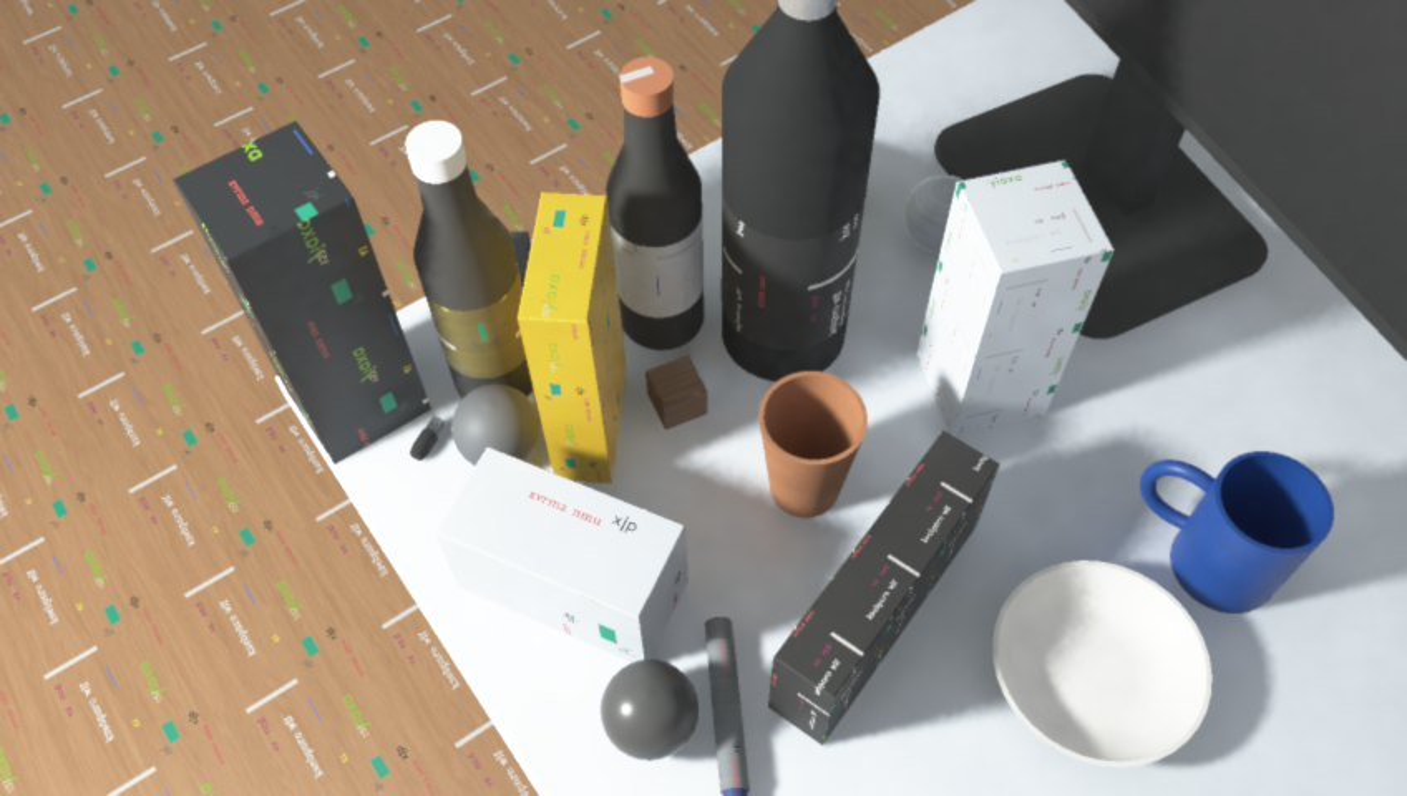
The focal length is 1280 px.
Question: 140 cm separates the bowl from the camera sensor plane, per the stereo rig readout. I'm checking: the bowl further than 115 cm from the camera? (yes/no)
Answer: Yes.

